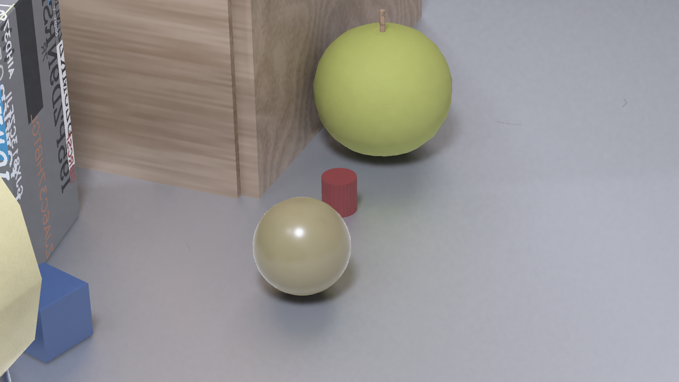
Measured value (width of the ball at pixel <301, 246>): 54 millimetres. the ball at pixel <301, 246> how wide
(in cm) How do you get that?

Actual size ≈ 5.4 cm (given)
There's nothing to calculate: the width is 5.4 cm.
